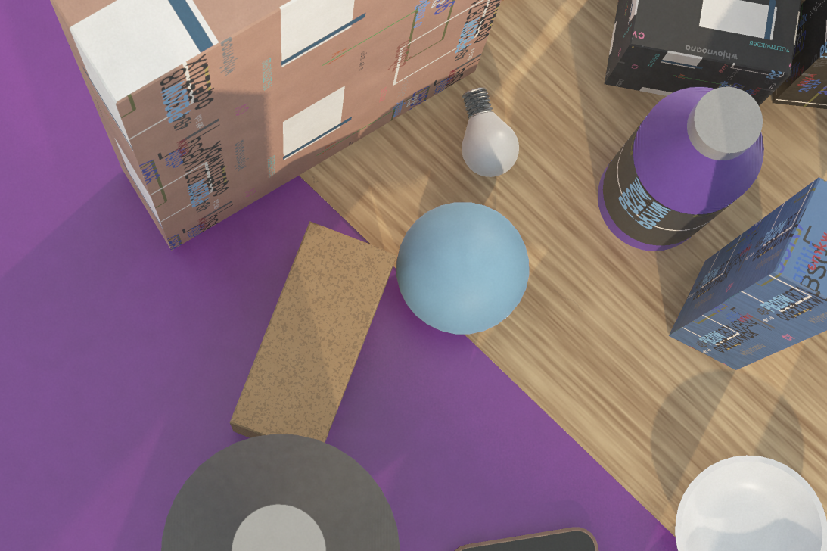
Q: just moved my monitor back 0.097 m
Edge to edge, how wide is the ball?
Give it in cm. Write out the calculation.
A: Distance ≈ 79.0 cm
Edge pixels: (396, 267), (528, 267)
Apparent span = 528 - 396 = 132 px
Focal length ≈ 1600 px
Actual span = distance * apparent span / focal length = 79.0 * 132 / 1600 = 6.5 cm
